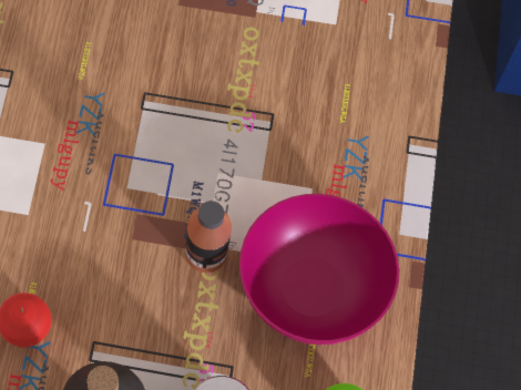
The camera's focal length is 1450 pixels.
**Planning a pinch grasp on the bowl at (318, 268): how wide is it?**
~0.19 meters.

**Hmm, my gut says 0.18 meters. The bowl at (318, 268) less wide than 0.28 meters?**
Yes.

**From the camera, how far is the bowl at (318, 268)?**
~1.76 meters.

